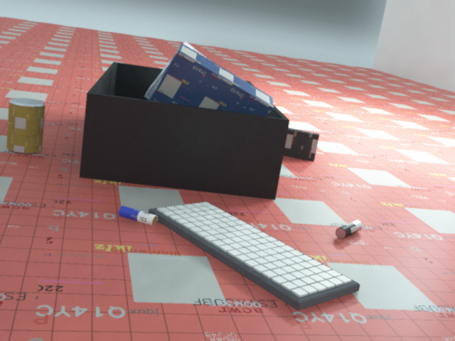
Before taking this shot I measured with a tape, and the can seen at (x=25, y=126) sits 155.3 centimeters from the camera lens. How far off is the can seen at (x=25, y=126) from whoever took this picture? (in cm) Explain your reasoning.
Depth = 155.3 cm (your figure)
No estimate is needed, so the answer is 155.3 cm.
